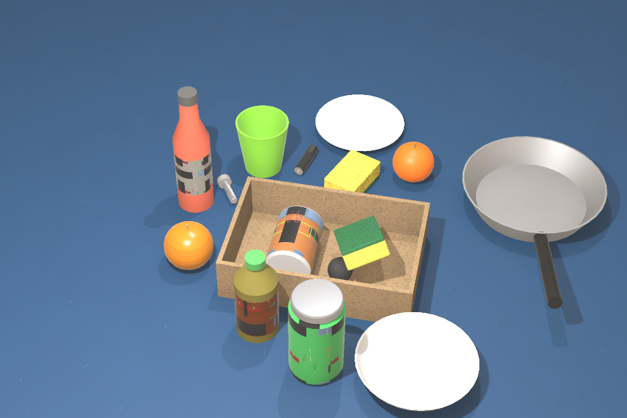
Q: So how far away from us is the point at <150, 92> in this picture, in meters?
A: 2.13 meters.
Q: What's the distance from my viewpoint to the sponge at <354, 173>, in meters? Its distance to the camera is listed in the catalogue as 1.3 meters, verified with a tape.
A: 1.3 meters.
